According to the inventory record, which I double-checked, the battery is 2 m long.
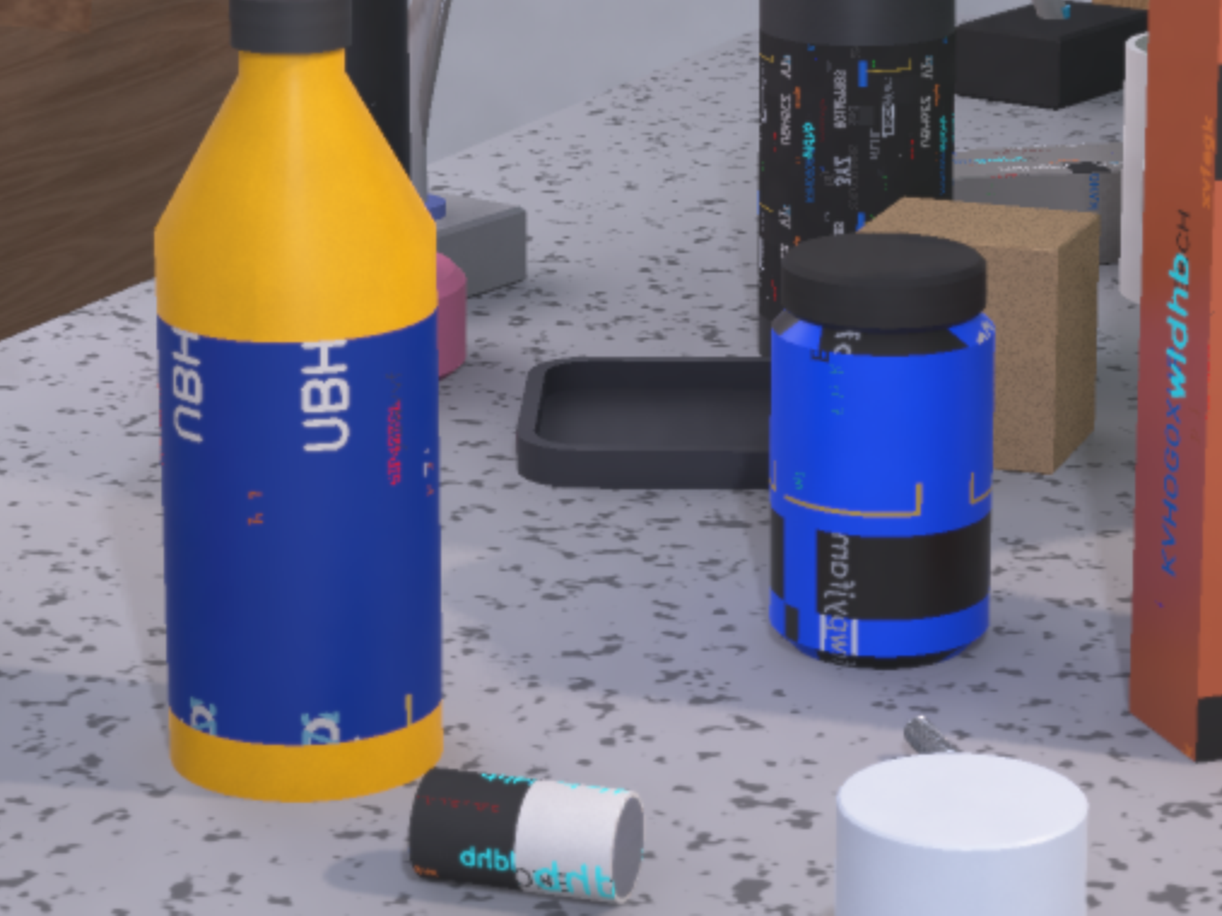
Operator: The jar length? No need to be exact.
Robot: 5 inches.
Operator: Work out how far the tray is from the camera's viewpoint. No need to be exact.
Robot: 51 inches.
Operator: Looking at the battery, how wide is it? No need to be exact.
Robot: 1 inch.
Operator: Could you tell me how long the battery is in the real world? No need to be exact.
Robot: That 2 m doesn't fit this picture. I'd estimate 2 inches.
